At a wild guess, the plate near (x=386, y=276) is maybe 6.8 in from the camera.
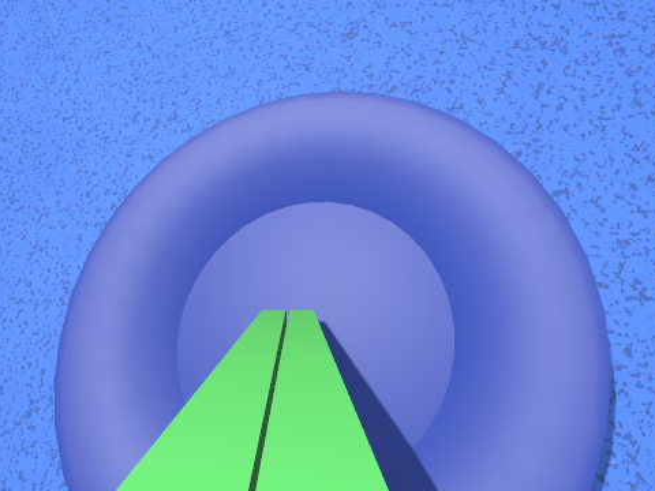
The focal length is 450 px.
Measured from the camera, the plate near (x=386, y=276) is 4.9 in away.
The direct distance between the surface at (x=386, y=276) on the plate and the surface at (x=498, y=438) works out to 1.9 in.
